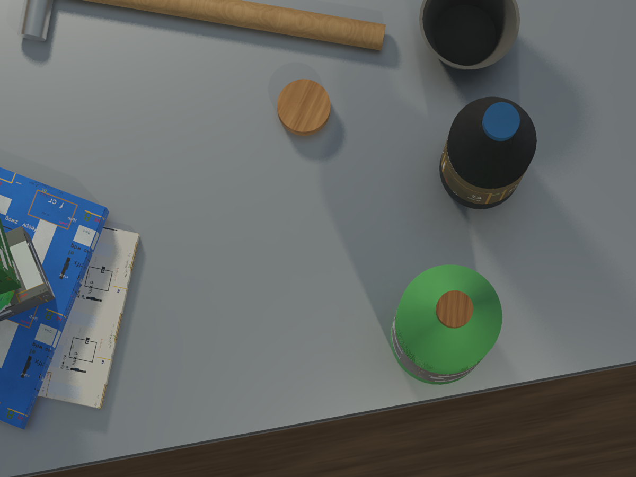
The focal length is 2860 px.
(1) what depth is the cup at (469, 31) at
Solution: The camera depth at the cup at (469, 31) is 266 centimeters.
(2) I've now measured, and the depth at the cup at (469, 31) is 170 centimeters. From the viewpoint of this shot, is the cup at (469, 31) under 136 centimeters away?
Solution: No.
